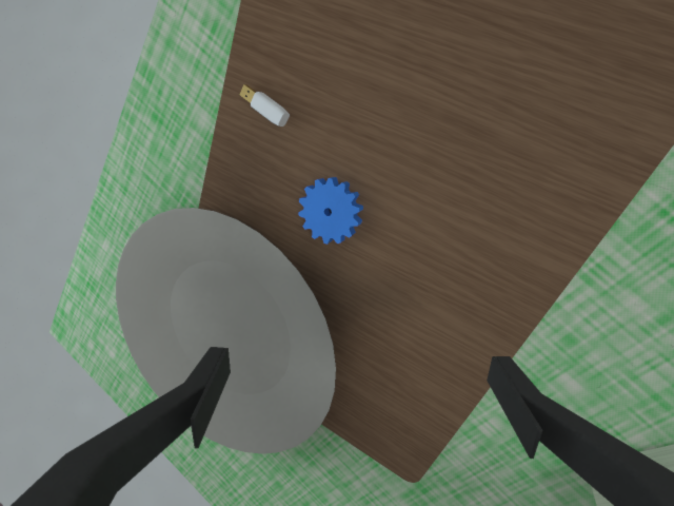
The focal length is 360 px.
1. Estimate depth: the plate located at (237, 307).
32.6 cm
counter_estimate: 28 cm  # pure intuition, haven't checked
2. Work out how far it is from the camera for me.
32.6 cm
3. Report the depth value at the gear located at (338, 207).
25.5 cm
